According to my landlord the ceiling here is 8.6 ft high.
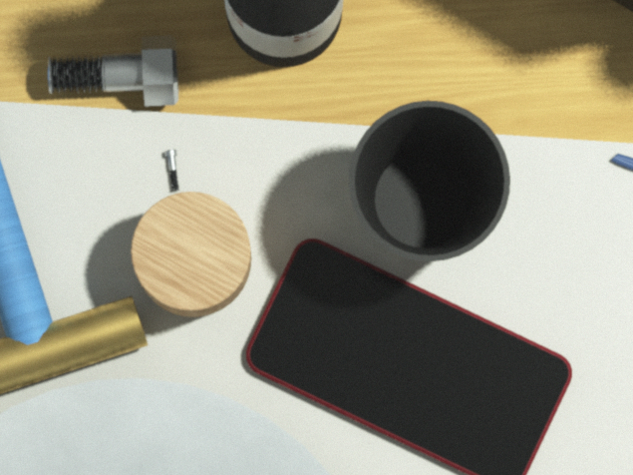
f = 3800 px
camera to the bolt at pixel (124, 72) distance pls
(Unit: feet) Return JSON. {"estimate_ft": 6.4}
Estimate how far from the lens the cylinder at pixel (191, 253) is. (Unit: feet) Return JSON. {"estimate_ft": 6.2}
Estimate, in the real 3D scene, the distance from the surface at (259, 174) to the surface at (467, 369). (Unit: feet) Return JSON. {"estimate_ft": 0.5}
